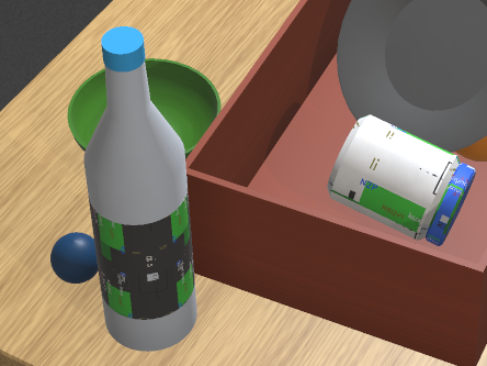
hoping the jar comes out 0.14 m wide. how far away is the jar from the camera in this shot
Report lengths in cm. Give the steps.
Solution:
True span ~ 7.7 cm
Edge pixels: (380, 221), (420, 139)
Apparent span = sqrt((420 - 380)**2 + (221 - 139)**2) = 91 px
Focal length ~ 1670 px
Distance from the camera = focal length * true span / apparent span = 1670 * 7.7 / 91 = 141.3 cm
